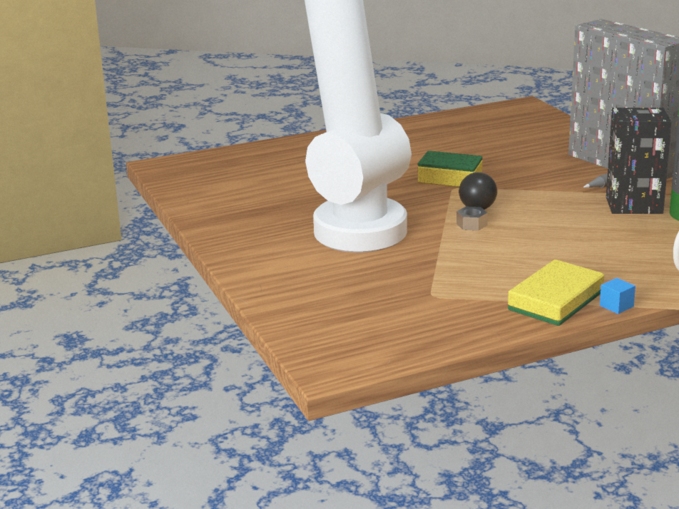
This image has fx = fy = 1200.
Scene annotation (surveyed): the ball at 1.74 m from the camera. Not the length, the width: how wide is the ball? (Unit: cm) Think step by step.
Distance: about 174.0 cm (as stated)
Edges: (459, 187), (496, 193)
Size in pixels = sqrt((496 - 459)^2 + (193 - 187)^2) = 37 px
Actual size = distance * size in pixels / focal length = 174.0 * 37 / 1200 = 5.4 cm
